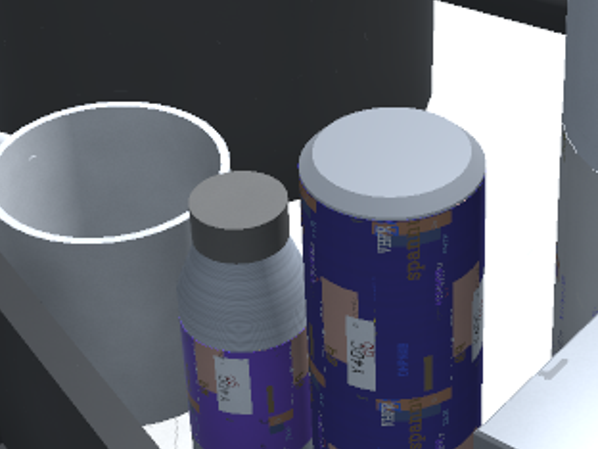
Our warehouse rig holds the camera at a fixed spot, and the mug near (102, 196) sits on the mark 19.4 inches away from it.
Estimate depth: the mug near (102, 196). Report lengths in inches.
19.4 inches
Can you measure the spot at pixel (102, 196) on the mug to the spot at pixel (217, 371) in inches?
About 3.5 inches
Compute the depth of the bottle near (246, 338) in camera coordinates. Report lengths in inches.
About 16.3 inches
